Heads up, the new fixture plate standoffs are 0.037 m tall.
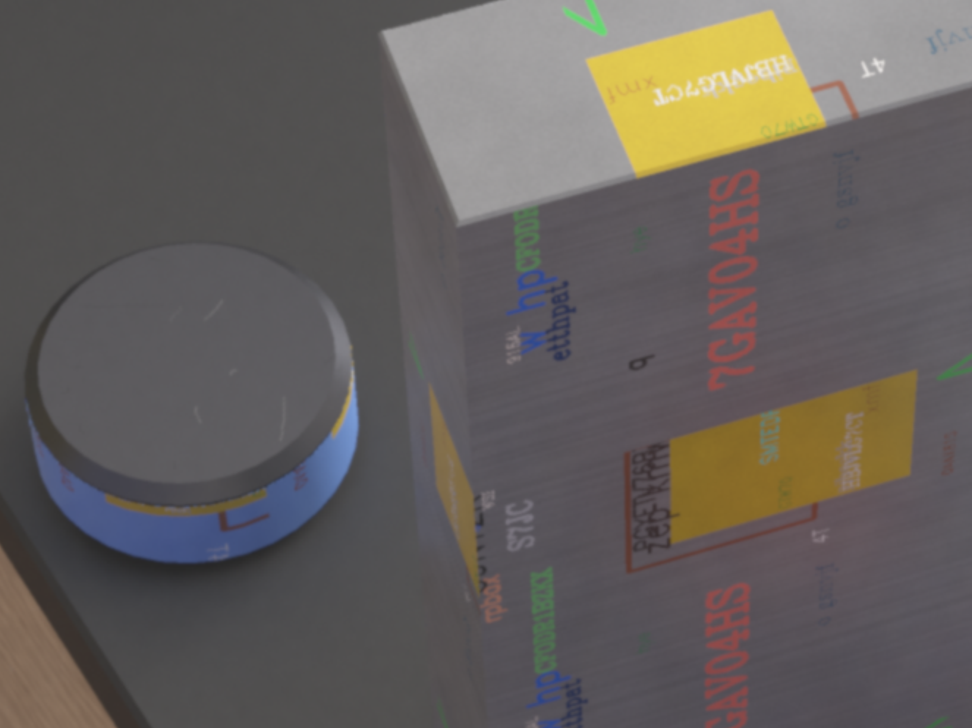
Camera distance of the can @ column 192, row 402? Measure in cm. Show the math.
True size ≈ 8.3 cm
Opposite edges: (30, 418), (354, 387)
Size in the image = √((354 - 30)² + (418 - 387)²) = 325 px
Focal length ≈ 4510 px
Depth = focal length × true size / size in the image = 4510 × 8.3 / 325 = 115.2 cm
